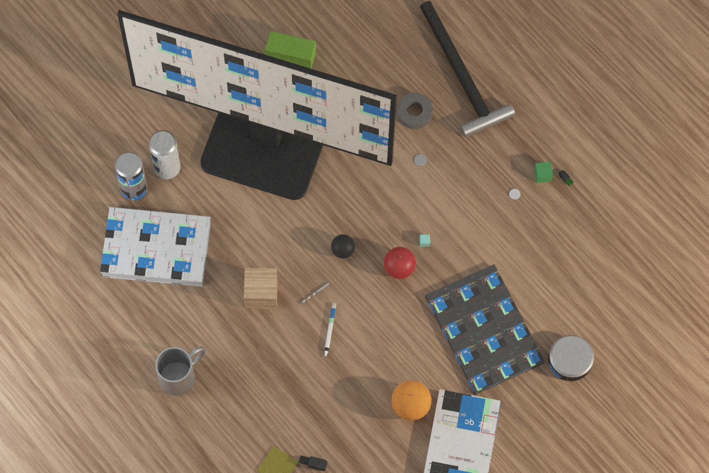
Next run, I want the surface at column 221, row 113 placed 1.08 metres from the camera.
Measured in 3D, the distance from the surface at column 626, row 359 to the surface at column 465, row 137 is 0.55 metres.
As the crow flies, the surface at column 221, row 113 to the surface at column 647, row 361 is 0.97 metres.
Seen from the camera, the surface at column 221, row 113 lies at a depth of 4.49 metres.
